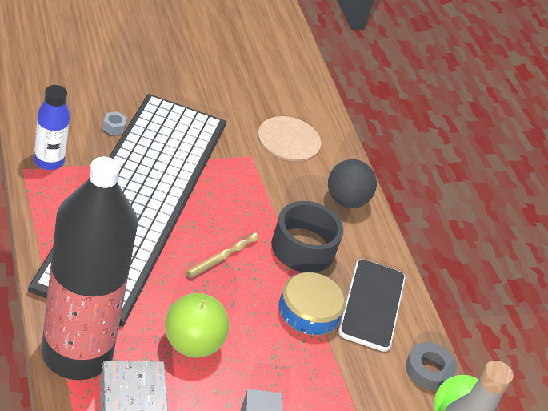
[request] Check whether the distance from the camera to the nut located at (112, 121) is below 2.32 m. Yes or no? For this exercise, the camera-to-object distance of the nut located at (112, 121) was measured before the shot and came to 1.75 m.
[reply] yes
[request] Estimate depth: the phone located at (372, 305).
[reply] 1.58 m
